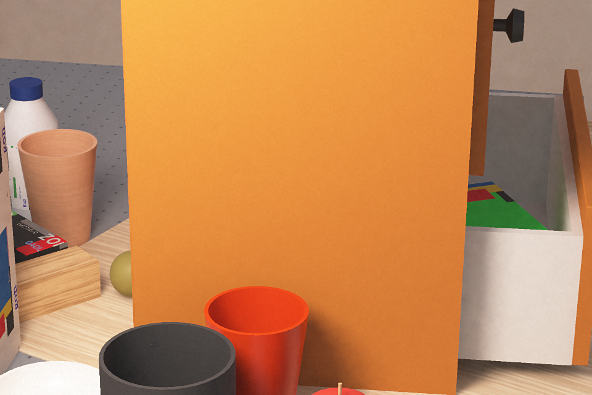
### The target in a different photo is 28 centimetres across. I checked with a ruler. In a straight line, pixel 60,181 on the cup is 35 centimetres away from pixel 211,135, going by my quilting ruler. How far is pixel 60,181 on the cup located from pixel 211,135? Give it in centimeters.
35 centimetres

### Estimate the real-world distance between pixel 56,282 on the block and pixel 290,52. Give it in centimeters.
approximately 39 centimetres

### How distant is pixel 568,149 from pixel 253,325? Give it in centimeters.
approximately 39 centimetres

